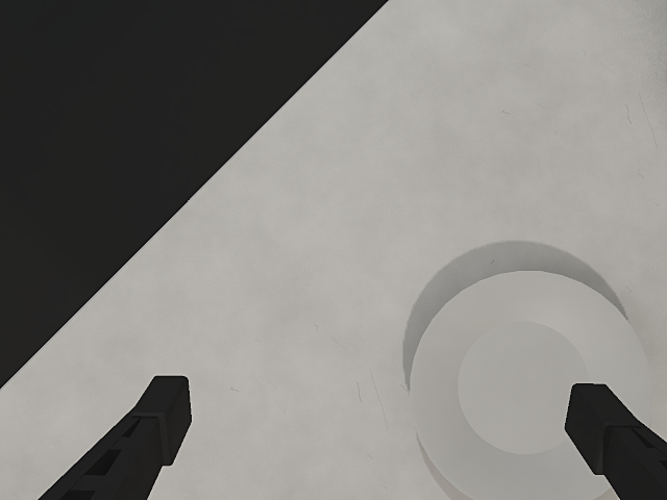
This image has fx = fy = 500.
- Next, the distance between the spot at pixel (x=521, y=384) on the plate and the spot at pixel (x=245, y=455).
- 20.3 cm
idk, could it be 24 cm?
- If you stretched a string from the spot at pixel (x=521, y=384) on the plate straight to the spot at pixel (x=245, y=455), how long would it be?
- 20.3 cm
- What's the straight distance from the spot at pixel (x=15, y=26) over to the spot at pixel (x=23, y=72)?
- 11.6 cm
